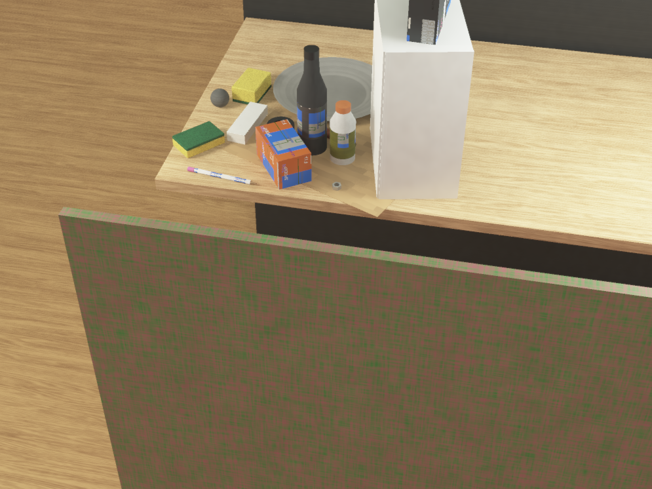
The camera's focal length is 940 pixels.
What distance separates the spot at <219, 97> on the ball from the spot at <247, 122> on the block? 10 centimetres.
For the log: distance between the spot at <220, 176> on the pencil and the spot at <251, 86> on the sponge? 28 centimetres.
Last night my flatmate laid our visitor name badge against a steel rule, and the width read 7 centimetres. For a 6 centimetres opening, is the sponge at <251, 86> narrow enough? No.
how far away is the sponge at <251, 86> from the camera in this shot 205 centimetres.
